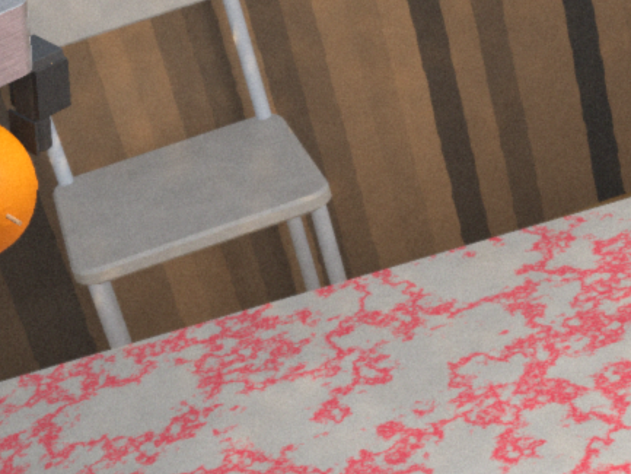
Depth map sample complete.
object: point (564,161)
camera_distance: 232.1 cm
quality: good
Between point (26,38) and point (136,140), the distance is 158.2 cm.
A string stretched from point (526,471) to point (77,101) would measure 151.4 cm.
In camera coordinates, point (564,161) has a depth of 232.1 cm.
